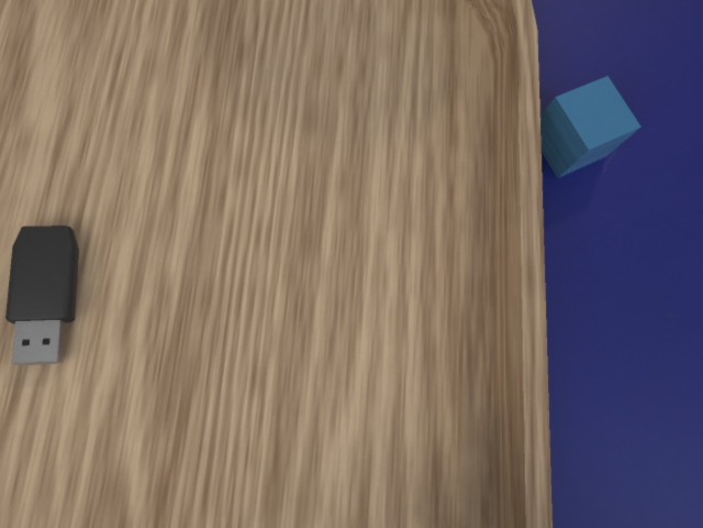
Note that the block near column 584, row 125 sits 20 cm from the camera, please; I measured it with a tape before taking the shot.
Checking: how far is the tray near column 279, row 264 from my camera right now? 19.1 cm
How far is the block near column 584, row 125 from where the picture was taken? 20 cm
